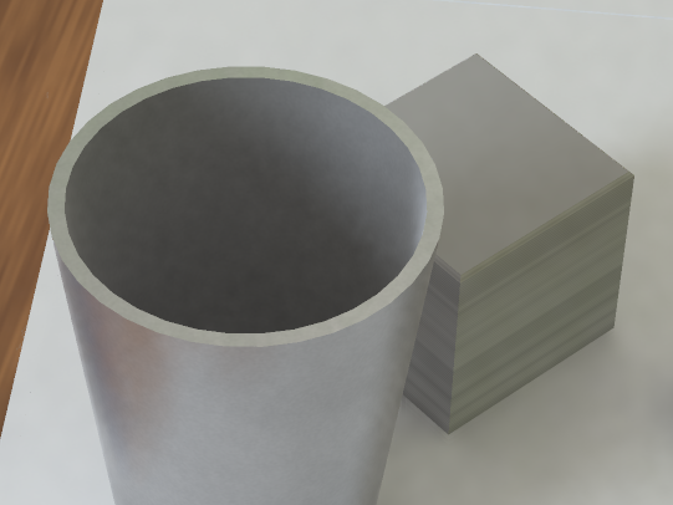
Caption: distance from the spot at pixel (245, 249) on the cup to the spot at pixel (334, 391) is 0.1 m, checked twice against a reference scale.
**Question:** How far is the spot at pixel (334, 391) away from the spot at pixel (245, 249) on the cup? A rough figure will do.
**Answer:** 0.1 m

